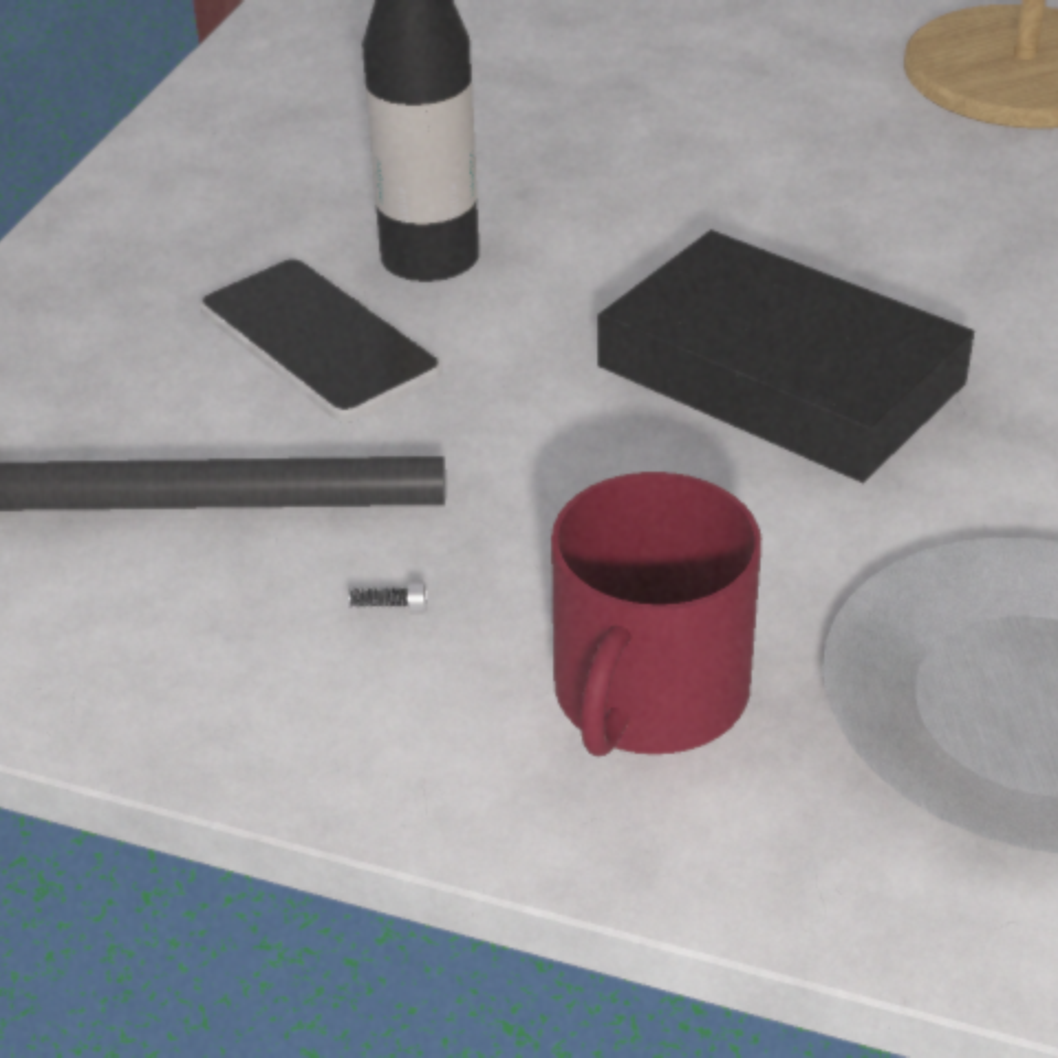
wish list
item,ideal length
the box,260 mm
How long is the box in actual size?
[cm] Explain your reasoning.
Distance ≈ 100.4 cm
Opposite edges: (625, 293), (935, 413)
Apparent size = sqrt((935 - 625)^2 + (413 - 293)^2) = 332 px
Focal length ≈ 1880 px
True size = distance * apparent size / focal length = 100.4 * 332 / 1880 = 17.7 cm
